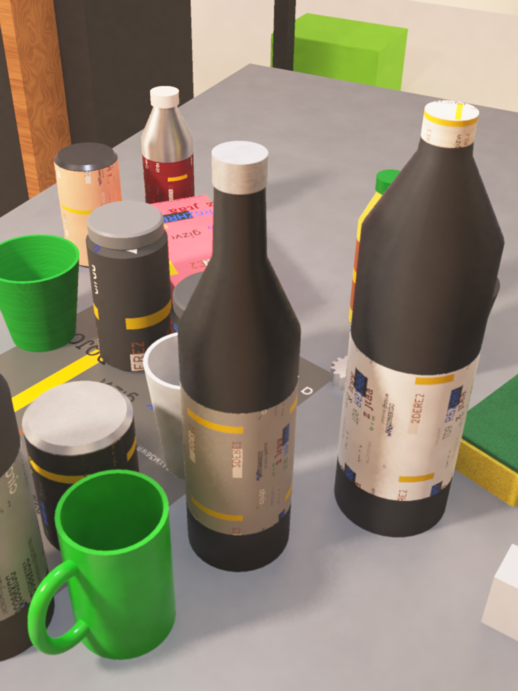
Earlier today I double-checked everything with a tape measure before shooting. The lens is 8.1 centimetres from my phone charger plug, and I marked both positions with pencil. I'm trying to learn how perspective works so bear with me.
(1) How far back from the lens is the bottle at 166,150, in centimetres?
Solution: approx. 88.9 centimeters
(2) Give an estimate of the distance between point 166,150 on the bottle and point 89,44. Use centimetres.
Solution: approx. 103.6 centimeters
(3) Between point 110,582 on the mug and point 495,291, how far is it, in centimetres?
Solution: approx. 41.8 centimeters
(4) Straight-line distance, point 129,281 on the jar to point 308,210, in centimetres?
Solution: approx. 38.8 centimeters
